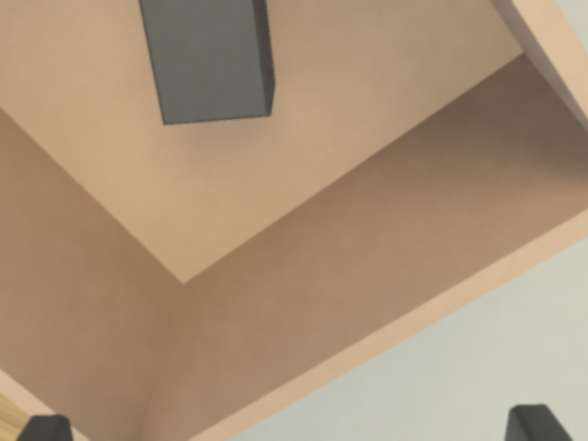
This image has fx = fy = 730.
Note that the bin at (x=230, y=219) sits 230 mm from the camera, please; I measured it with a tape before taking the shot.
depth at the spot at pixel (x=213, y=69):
178 mm
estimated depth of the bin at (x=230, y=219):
230 mm
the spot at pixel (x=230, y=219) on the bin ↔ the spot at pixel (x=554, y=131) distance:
105 mm
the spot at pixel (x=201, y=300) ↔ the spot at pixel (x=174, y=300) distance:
14 mm
